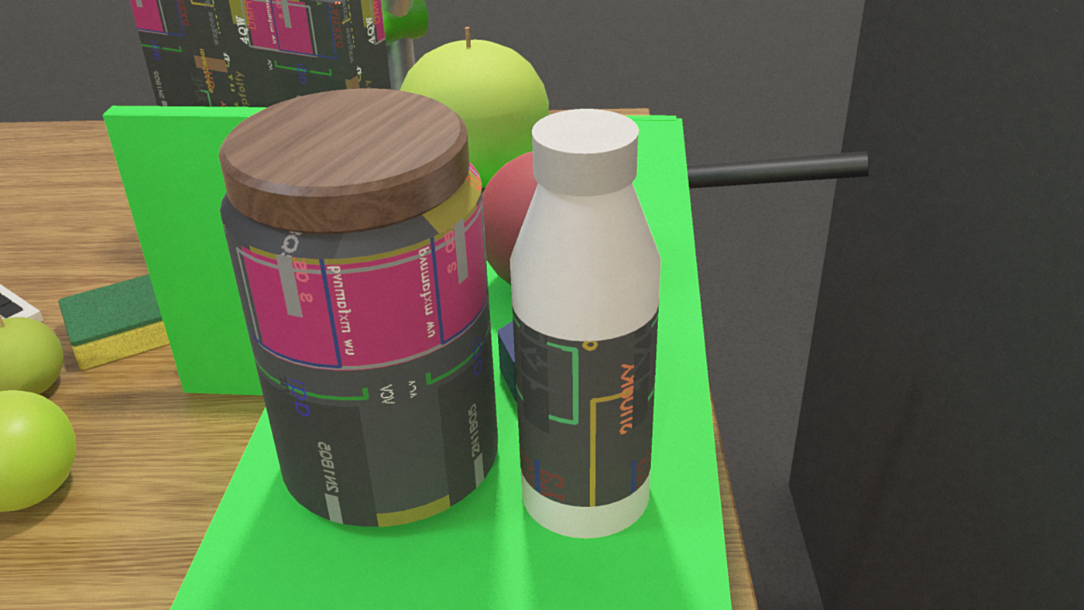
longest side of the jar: 146 mm
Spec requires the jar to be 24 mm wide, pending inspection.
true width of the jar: 77 mm
